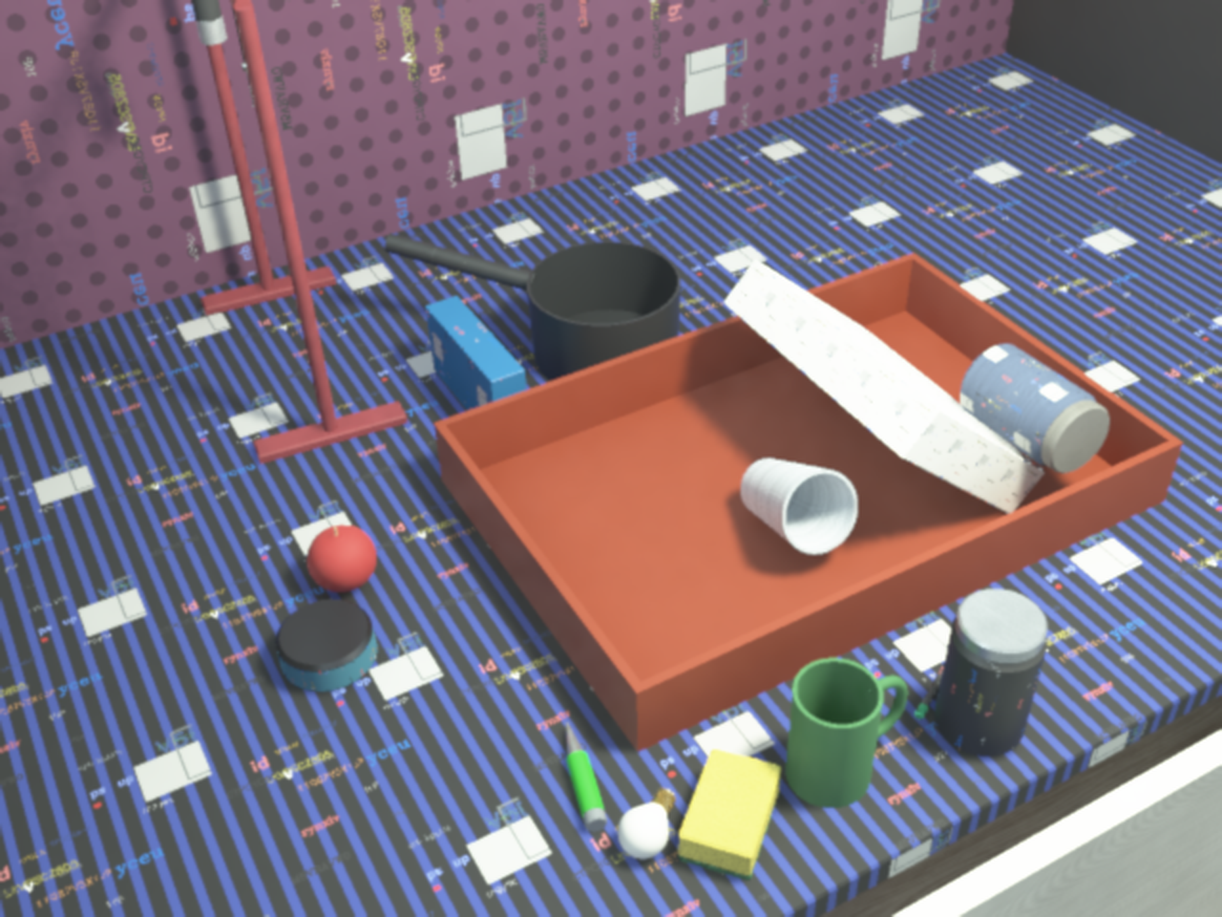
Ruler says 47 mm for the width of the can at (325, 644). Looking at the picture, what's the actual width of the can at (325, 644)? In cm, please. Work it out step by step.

True size = 4.7 cm, as given
Answer: 4.7 cm
